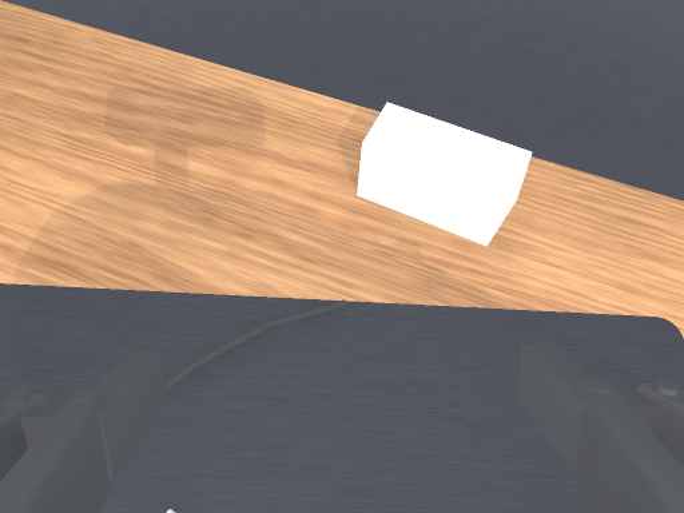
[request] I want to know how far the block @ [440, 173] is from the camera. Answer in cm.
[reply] approx. 23.6 cm
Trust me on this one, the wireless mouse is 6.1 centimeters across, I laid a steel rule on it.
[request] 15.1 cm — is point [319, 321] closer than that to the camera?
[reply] no
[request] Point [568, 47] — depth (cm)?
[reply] approx. 141.4 cm
